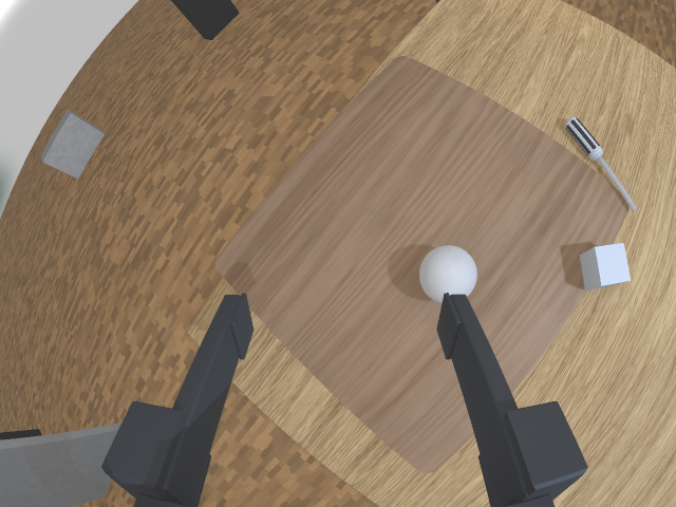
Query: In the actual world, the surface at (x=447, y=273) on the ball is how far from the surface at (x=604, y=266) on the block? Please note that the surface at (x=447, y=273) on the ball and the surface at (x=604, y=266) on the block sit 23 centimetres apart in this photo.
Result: 23 centimetres
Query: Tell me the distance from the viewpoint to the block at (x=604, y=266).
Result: 33.6 centimetres
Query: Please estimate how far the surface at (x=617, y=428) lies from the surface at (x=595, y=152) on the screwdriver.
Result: 43.7 centimetres
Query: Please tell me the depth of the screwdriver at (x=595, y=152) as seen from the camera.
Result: 39.5 centimetres
